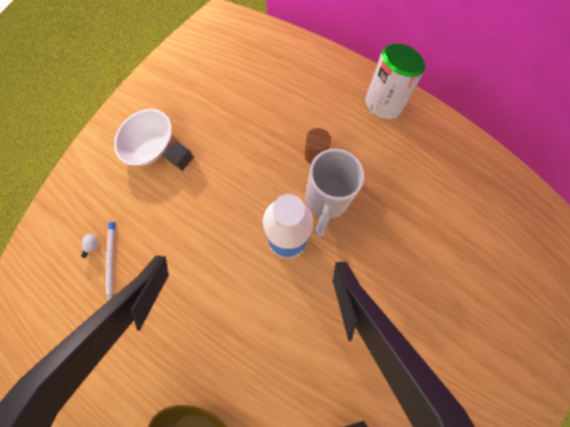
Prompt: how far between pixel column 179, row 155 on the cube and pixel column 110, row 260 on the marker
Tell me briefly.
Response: About 7.5 inches apart.

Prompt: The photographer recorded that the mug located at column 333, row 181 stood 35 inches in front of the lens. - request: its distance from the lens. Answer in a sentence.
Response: The depth is 35 inches.

